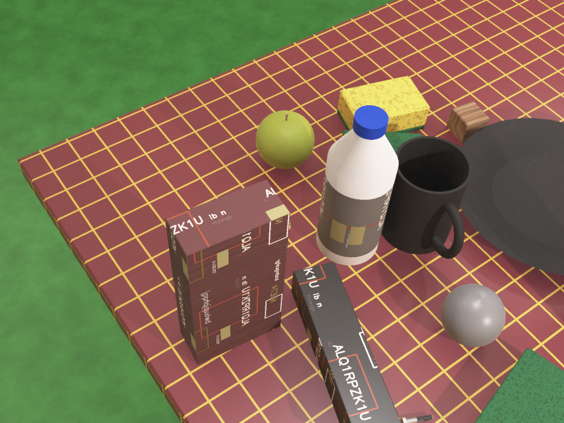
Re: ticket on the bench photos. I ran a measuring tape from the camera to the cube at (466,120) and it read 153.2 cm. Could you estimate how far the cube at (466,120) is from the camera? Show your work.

Depth = 153.2 cm (given)
There's nothing to calculate: the depth is 153.2 cm.
